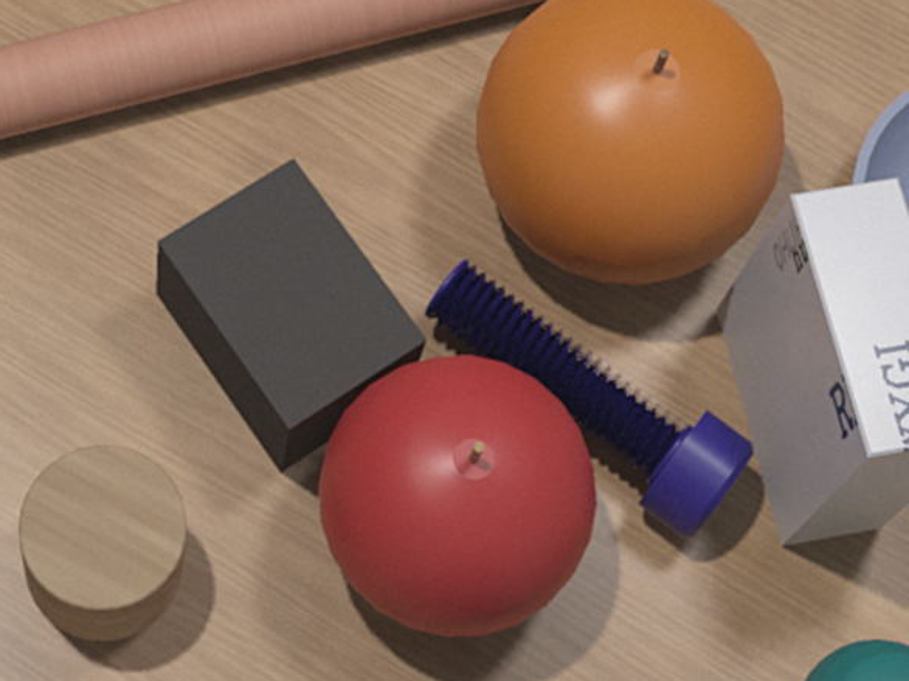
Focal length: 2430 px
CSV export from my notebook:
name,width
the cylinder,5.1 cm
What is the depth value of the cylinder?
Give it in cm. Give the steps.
Actual size ~ 5.1 cm (given)
Opposite edges: (20, 542), (185, 542)
Apparent size = 185 - 20 = 165 px
Depth = focal length * actual size / apparent size = 2430 * 5.1 / 165 = 75.1 cm
